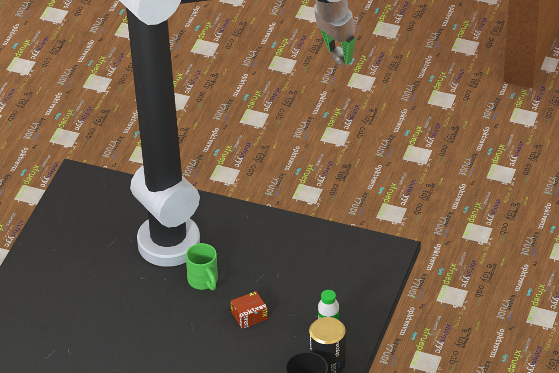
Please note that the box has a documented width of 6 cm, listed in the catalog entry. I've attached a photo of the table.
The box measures 6 cm across.
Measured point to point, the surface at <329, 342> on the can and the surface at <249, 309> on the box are 20 cm apart.
